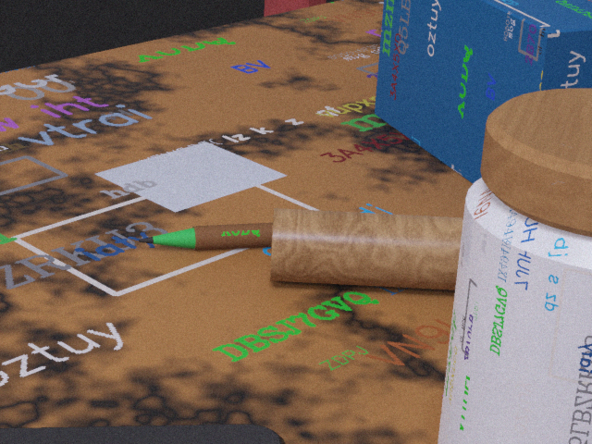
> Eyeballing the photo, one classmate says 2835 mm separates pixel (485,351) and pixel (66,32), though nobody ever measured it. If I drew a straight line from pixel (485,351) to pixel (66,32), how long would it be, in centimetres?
310.4
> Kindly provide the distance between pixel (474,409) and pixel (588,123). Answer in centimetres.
6.8
